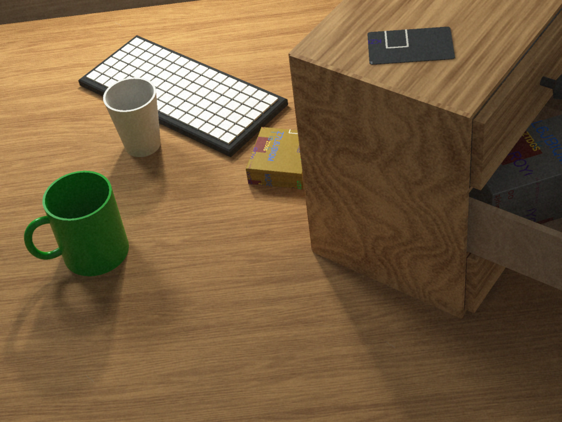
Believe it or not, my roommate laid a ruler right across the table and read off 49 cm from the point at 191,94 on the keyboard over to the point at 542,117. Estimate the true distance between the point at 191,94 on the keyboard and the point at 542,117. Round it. 49 cm
